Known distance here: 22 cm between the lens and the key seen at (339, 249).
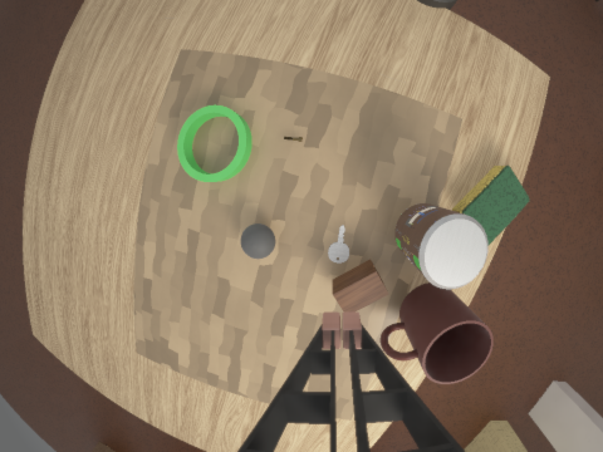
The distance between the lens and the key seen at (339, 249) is 22 cm.
